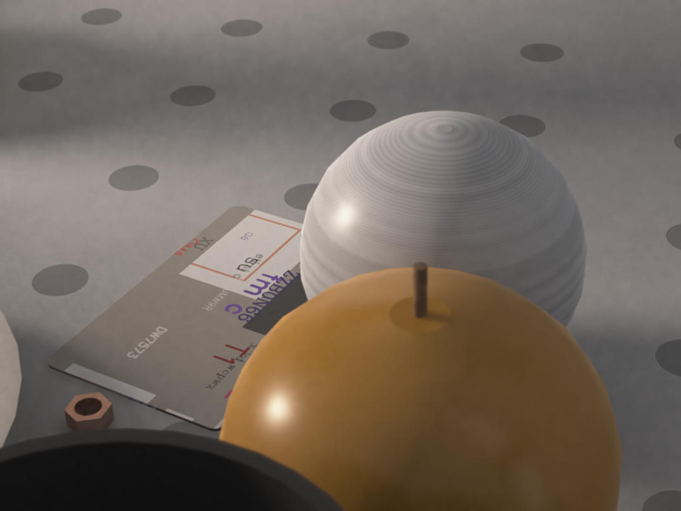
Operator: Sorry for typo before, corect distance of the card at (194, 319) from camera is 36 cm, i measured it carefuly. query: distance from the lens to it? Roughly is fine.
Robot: It's 36 cm away.
